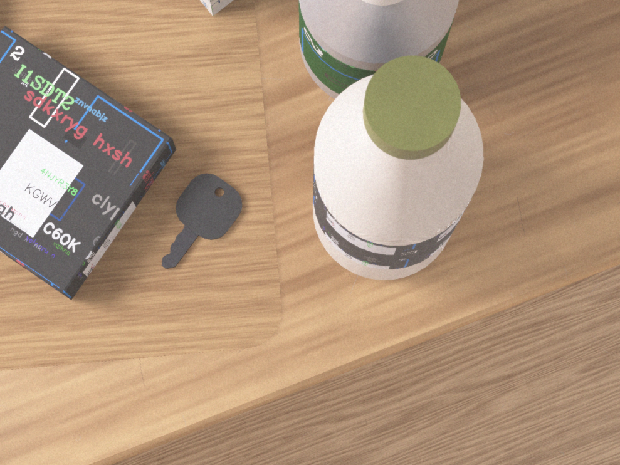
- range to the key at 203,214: 858 millimetres
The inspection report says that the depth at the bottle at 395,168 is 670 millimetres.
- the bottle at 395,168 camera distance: 670 millimetres
